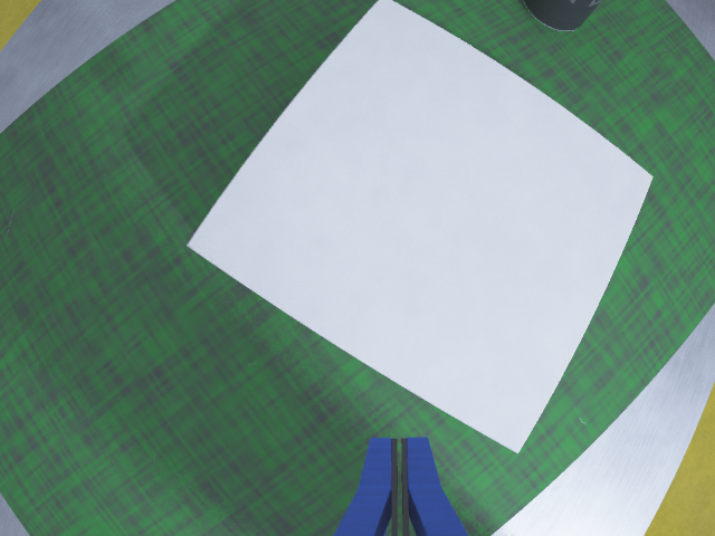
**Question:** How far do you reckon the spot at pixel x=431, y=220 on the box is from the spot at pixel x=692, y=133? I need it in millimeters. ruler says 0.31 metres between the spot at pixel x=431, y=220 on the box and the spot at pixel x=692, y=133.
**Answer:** 310 mm

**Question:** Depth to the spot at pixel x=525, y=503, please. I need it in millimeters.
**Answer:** about 306 mm

